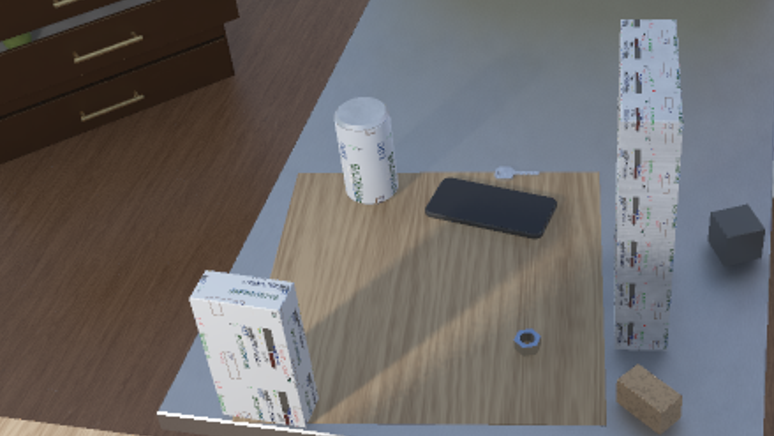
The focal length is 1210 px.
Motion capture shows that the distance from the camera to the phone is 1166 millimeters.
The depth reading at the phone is 1166 millimeters.
